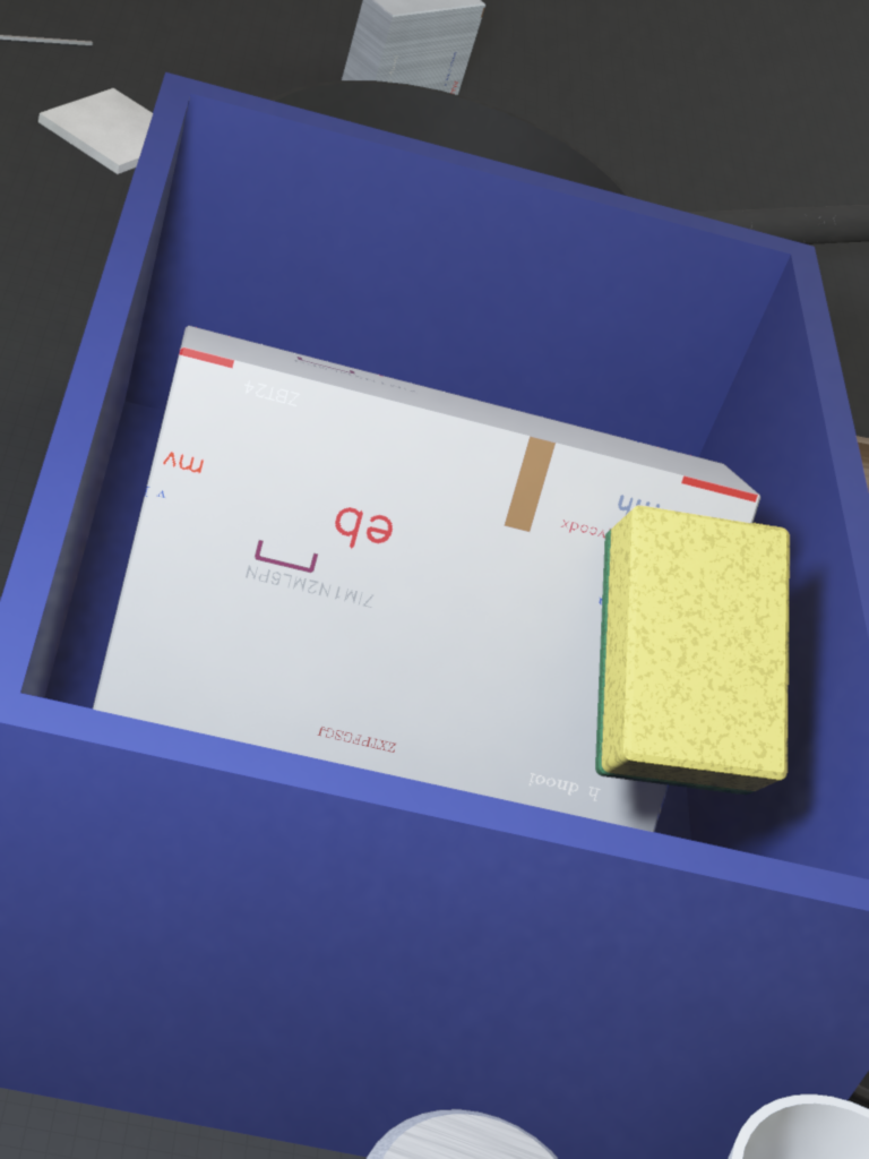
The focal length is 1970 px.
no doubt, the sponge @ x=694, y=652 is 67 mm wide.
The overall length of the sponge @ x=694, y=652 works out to 97 mm.
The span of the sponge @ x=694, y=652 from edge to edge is 67 mm.
